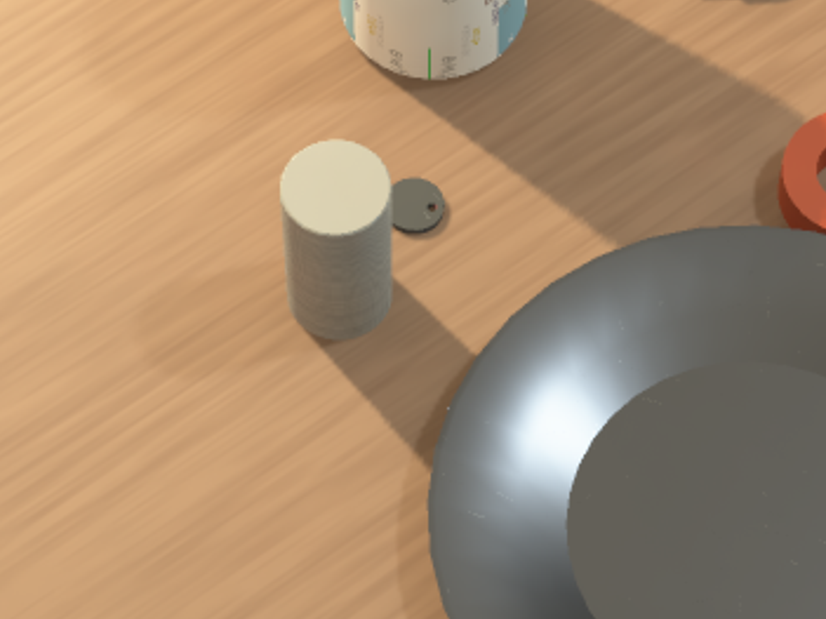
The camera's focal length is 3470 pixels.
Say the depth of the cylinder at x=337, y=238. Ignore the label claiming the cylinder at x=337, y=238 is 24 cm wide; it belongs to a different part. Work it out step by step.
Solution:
True span ≈ 4.1 cm
Edge pixels: (282, 242), (390, 237)
Span in pixels = sqrt((390 - 282)^2 + (242 - 237)^2) = 108 px
Distance = focal length * true span / span in pixels = 3470 * 4.1 / 108 = 131.7 cm
